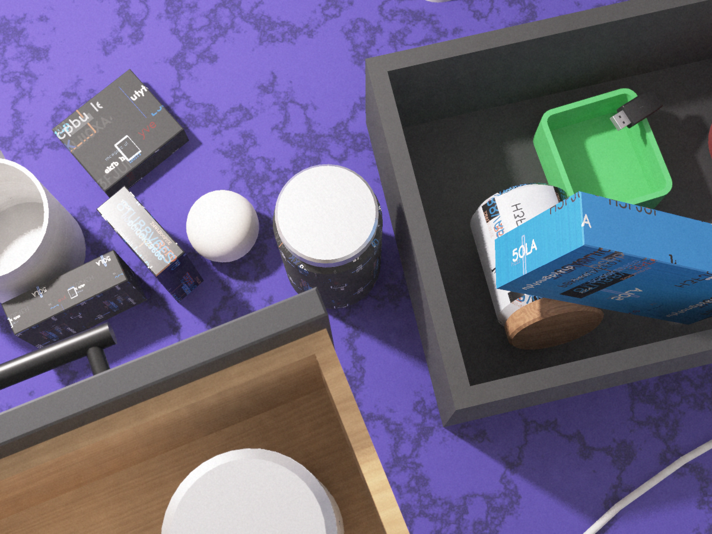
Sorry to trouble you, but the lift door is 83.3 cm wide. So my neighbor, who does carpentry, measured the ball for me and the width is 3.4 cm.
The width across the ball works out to 3.4 cm.
